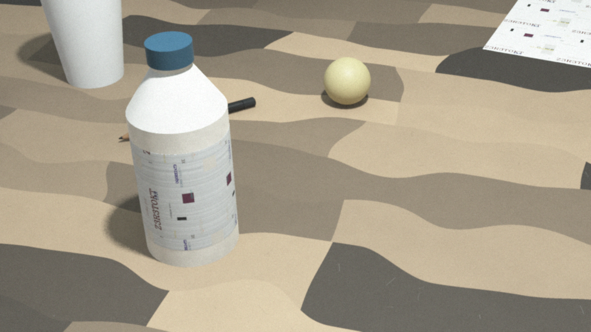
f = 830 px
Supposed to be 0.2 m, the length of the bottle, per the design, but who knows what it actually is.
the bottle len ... 0.16 m
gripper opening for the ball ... 0.04 m
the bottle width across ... 0.07 m
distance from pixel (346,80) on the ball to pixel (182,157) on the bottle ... 0.25 m
